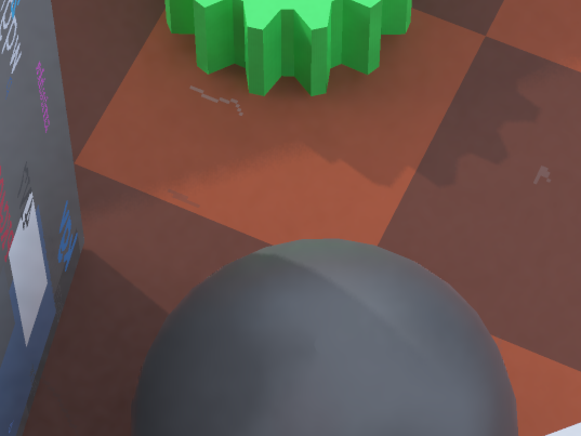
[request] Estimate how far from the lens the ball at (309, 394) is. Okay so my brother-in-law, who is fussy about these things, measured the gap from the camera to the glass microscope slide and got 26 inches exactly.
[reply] 10 inches
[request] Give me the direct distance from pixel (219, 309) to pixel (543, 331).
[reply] 2 inches
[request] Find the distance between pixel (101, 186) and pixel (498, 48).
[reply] 2 inches
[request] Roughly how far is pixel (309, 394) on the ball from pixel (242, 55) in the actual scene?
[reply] 3 inches
